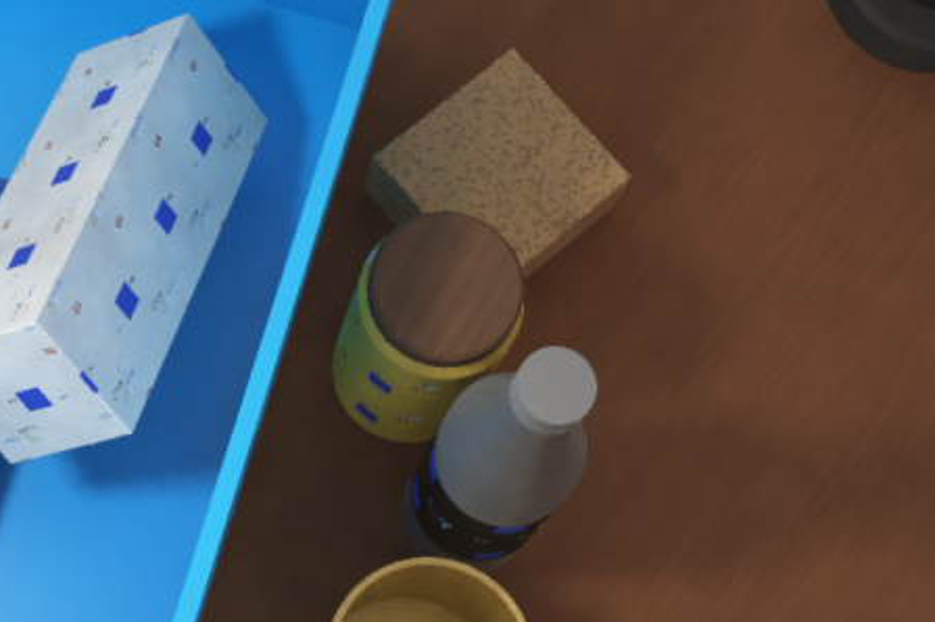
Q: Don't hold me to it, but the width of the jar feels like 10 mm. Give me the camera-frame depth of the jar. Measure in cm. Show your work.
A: Real size ≈ 6.8 cm
Edges: (353, 299), (504, 355)
Apparent size = √((504 − 353)² + (355 − 299)²) = 161 px
Focal length ≈ 2360 px
Depth = focal length × real size / apparent size = 2360 × 6.8 / 161 = 99.7 cm
